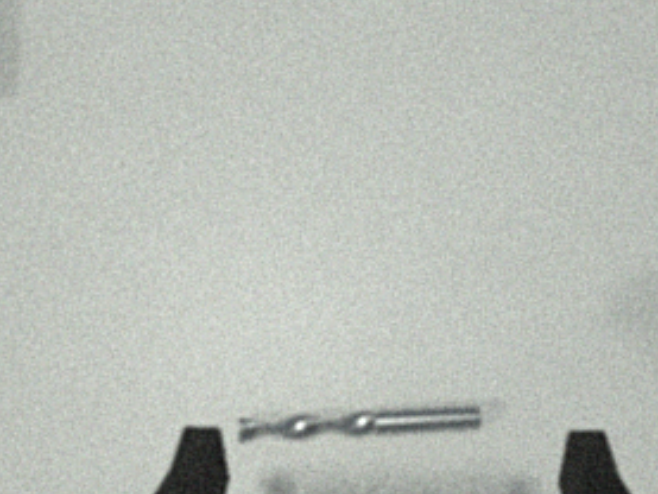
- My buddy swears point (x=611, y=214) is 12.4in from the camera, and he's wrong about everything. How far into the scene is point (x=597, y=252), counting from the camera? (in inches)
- 9.2in
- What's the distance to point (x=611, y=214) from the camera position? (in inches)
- 9.3in
